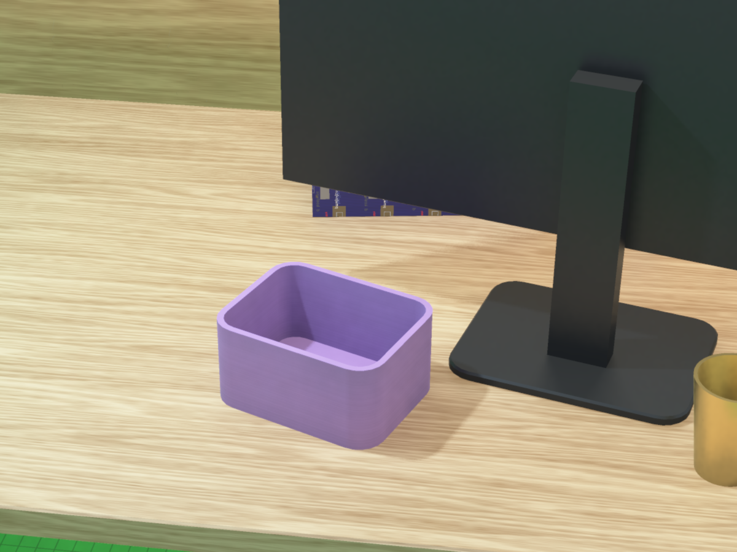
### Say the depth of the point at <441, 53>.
Approx. 1.34 meters.

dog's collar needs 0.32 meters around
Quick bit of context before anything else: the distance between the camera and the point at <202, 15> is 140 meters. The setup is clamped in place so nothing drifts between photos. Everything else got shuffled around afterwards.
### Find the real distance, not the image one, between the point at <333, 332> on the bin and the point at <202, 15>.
Approx. 0.69 meters.

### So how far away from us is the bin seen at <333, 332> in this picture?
Approx. 1.43 meters.

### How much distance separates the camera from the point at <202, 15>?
It looks closer to 1.97 meters, so I'd double-check that 140 meters.

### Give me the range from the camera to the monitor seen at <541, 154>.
Approx. 1.35 meters.

